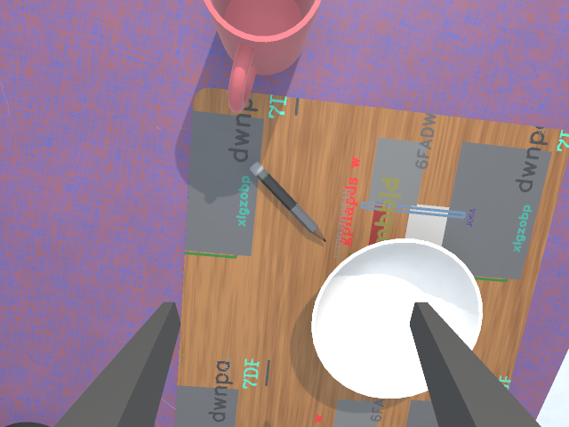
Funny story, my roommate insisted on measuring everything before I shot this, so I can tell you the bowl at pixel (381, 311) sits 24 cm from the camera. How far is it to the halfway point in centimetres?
12
